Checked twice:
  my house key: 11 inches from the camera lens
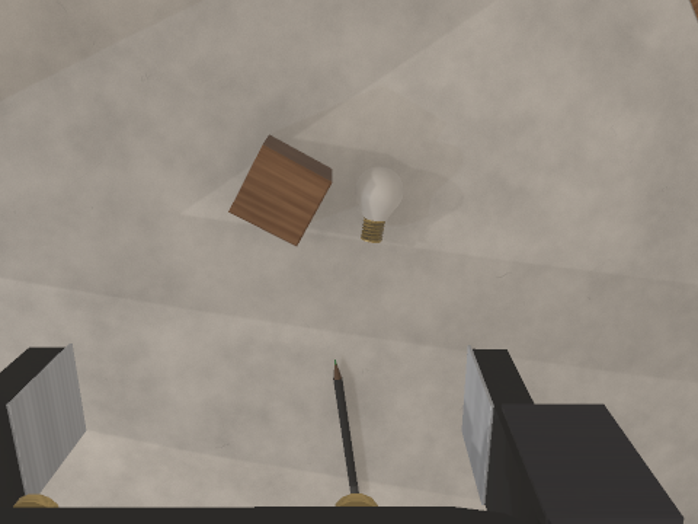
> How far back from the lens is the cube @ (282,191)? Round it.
16 inches
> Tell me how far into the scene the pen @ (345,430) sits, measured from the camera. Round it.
20 inches
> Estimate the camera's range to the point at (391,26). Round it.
16 inches
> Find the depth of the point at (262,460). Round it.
21 inches
